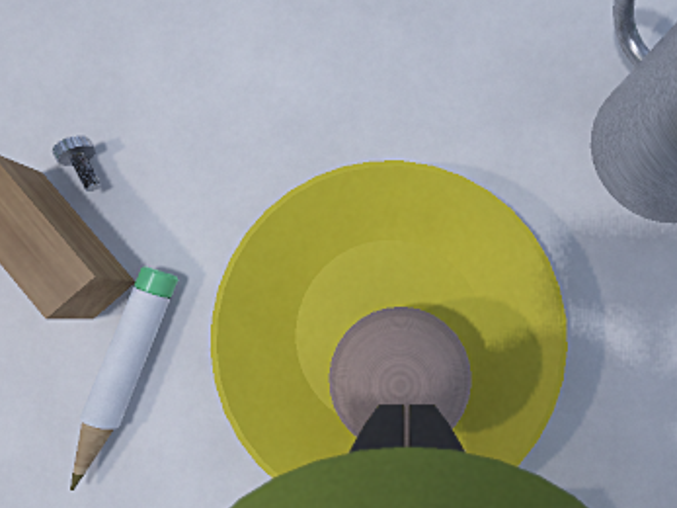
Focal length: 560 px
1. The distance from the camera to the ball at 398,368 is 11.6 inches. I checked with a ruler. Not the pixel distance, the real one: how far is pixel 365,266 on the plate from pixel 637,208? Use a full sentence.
Going straight from pixel 365,266 on the plate to pixel 637,208 covers 7.6 inches.
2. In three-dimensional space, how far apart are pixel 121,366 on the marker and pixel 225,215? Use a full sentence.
Measured point to point, pixel 121,366 on the marker and pixel 225,215 are 4.7 inches apart.
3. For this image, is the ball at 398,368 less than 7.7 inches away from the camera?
No
